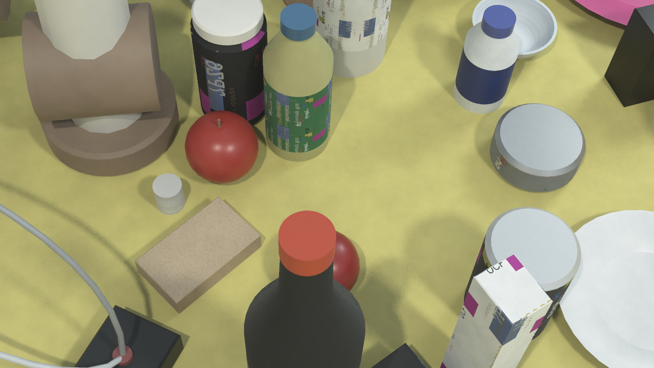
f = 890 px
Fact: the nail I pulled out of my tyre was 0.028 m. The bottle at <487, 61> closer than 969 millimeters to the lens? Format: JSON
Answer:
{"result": true}
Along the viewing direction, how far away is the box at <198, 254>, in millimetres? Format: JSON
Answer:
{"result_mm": 771}
